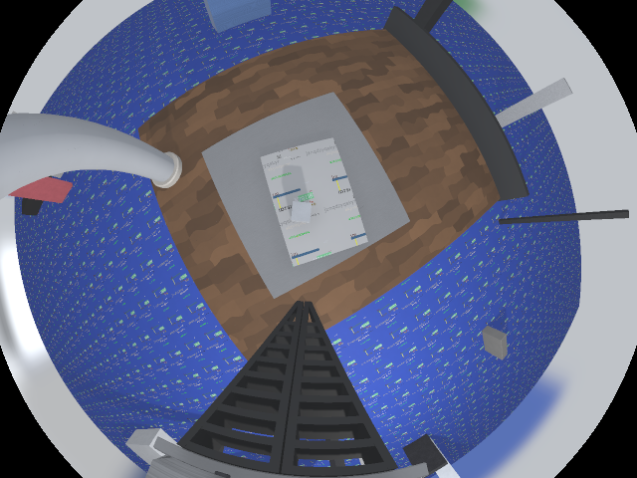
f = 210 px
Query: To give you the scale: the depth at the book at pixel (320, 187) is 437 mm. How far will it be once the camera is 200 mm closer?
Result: 237 mm
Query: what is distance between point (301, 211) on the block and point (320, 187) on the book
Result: 80 mm
